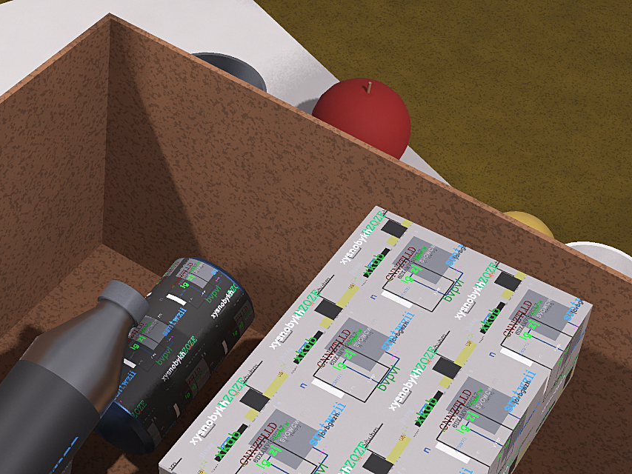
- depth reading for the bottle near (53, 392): 0.782 m
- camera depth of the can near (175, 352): 0.863 m
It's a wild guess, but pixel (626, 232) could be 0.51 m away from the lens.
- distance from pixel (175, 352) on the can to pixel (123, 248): 0.196 m
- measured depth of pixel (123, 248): 1.04 m
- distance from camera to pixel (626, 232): 2.414 m
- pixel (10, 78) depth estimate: 1.17 m
